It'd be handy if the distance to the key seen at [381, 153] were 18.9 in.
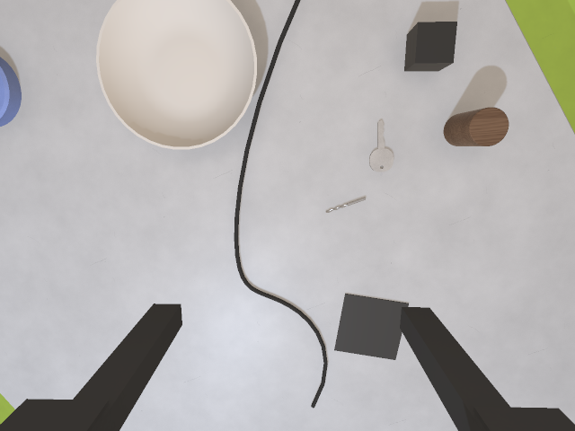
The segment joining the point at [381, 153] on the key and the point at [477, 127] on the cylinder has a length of 4 in.
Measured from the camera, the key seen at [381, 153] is 15.6 in away.
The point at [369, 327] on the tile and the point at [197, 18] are 16.9 in apart.
